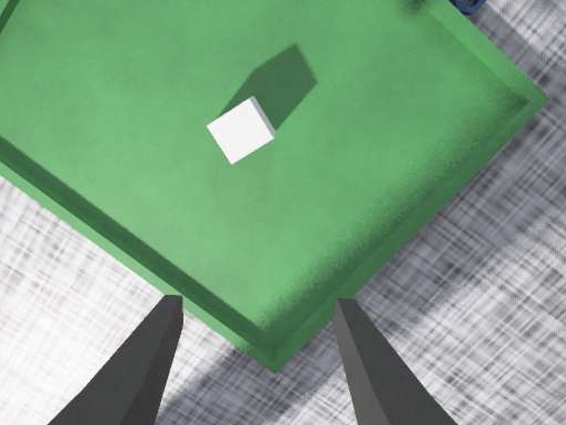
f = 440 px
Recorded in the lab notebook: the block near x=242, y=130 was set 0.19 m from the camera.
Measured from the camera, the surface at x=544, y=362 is 0.26 m away.
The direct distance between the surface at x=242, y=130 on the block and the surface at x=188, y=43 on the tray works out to 0.05 m.
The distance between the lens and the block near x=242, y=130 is 0.19 m.
